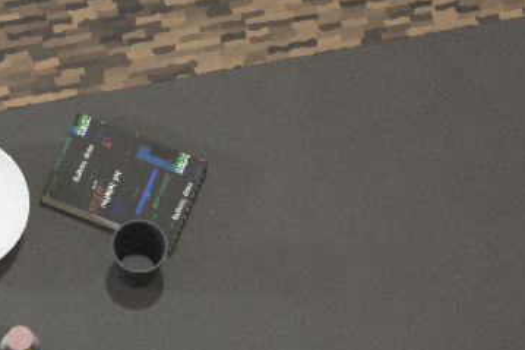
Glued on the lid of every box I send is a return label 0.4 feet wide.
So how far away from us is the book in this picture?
~8.9 feet
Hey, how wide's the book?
~0.6 feet
